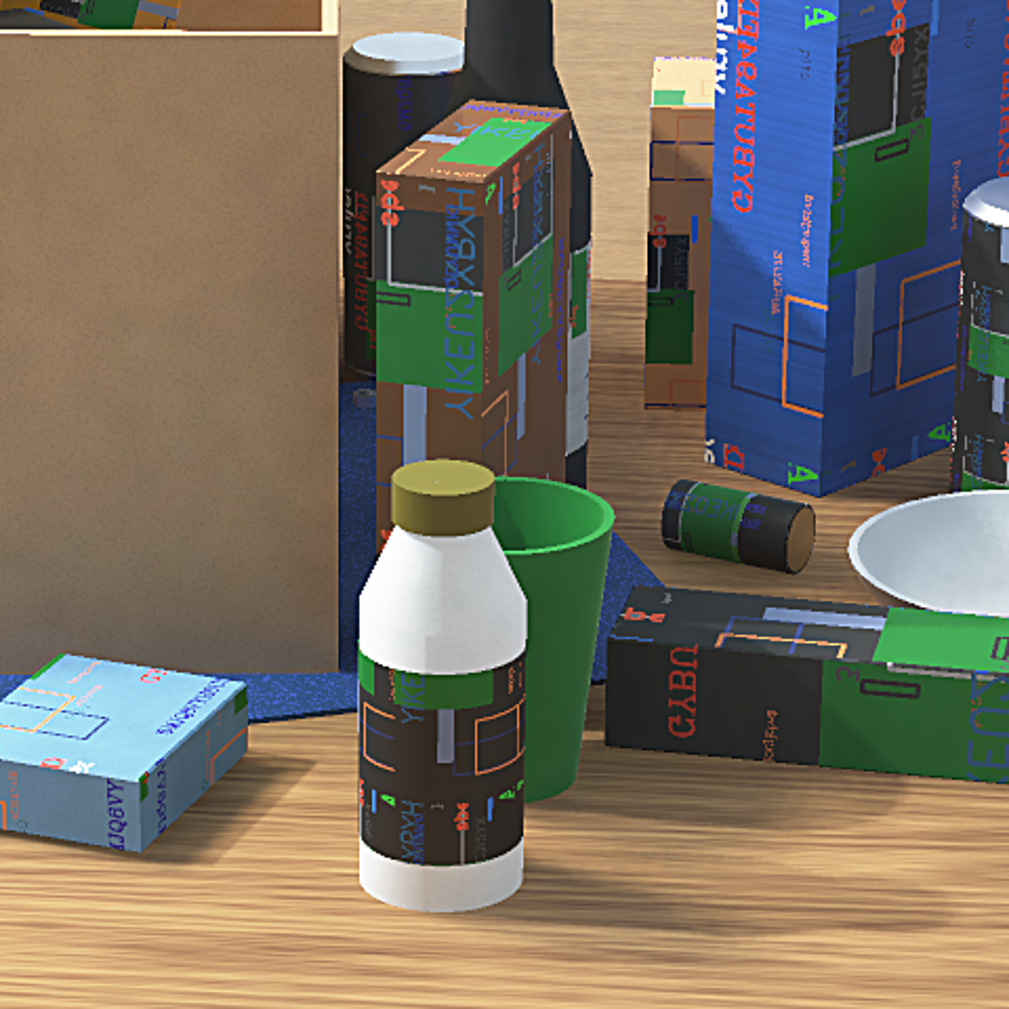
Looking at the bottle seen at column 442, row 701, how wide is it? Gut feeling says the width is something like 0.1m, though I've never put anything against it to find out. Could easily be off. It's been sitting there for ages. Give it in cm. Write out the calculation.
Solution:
Distance ~ 125.3 cm
Edges: (360, 686), (524, 686)
Apparent size = 524 - 360 = 164 px
Focal length ~ 4260 px
Actual size = distance * apparent size / focal length = 125.3 * 164 / 4260 = 4.8 cm
